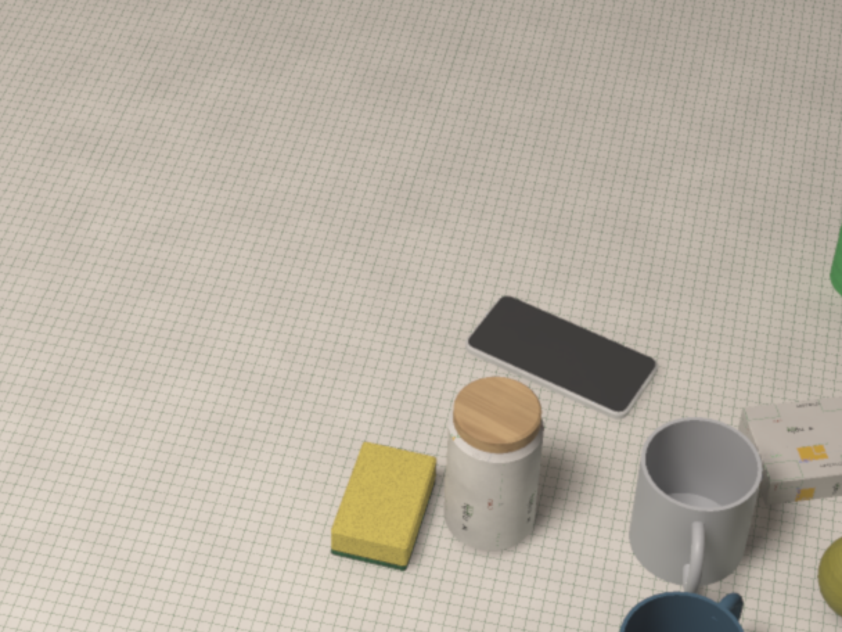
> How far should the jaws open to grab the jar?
Roughly 7 centimetres.
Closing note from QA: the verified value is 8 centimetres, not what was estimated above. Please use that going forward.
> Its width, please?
8 centimetres.
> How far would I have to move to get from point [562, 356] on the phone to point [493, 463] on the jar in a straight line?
Roughly 27 centimetres.
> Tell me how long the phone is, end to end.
Roughly 18 centimetres.
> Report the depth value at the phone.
Roughly 198 centimetres.
